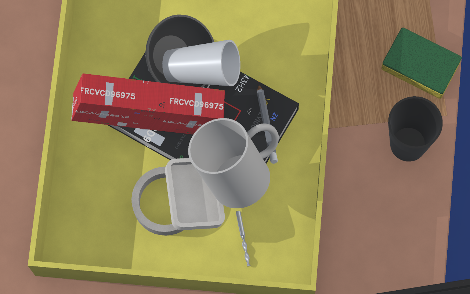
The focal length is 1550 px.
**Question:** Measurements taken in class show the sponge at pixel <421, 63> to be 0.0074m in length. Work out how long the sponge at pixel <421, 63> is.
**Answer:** I think there's been a mix-up: it looks like 0.1m, not 0.0074m.

